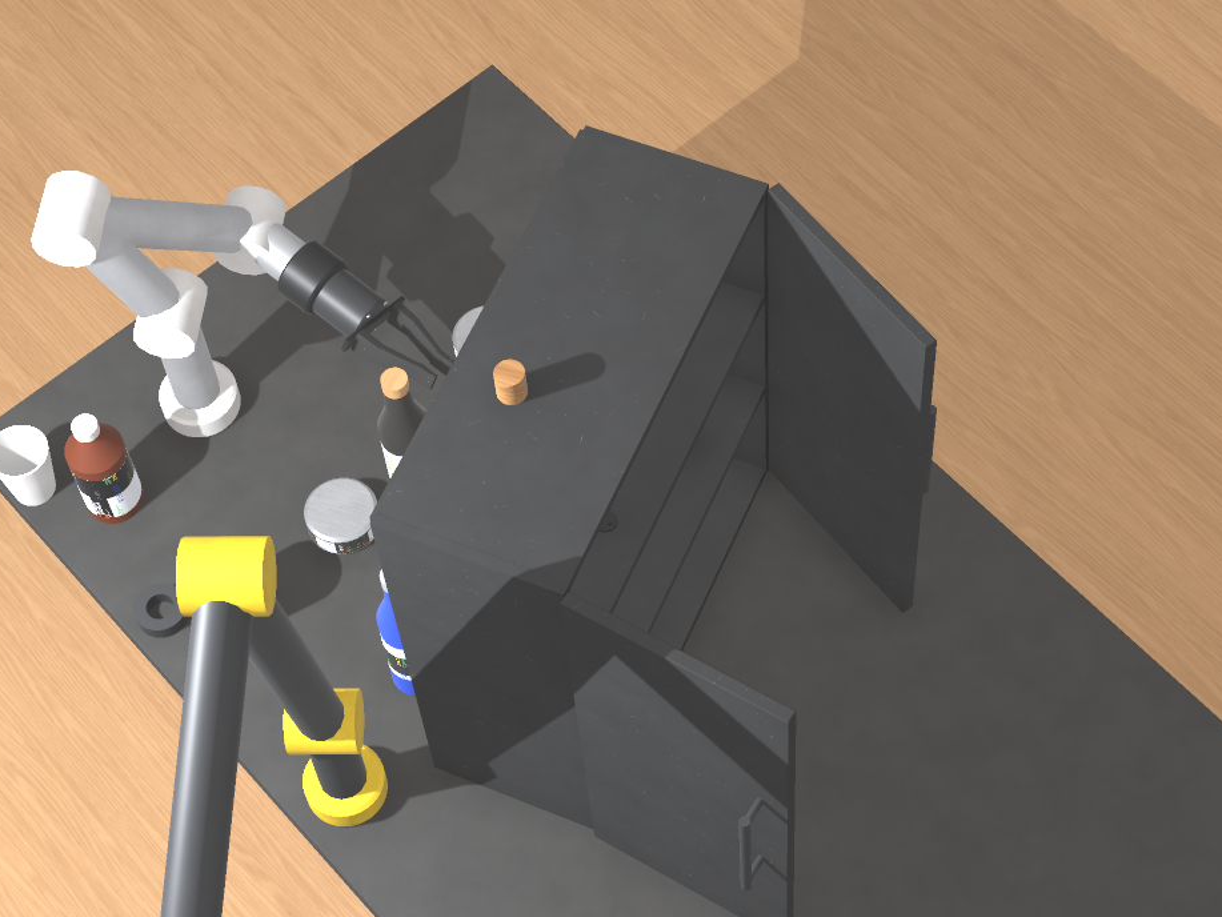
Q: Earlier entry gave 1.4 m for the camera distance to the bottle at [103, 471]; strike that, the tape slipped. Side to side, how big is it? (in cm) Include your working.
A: Depth ≈ 310.6 cm
Opposite edges: (74, 479), (129, 456)
Apparent size = sqrt((129 - 74)^2 + (479 - 456)^2) = 60 px
Focal length ≈ 2750 px
Physical size = depth * apparent size / focal length = 310.6 * 60 / 2750 = 6.8 cm
